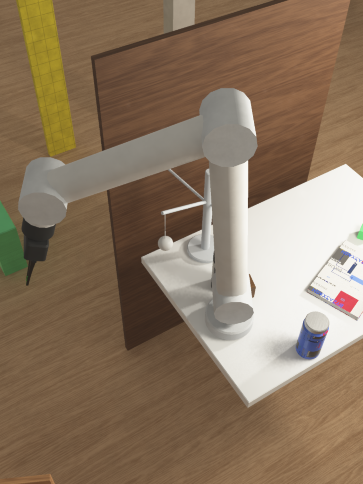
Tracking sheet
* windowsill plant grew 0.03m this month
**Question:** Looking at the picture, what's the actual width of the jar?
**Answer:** 0.06m

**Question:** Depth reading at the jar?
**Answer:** 1.38m

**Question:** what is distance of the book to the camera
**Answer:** 1.62m

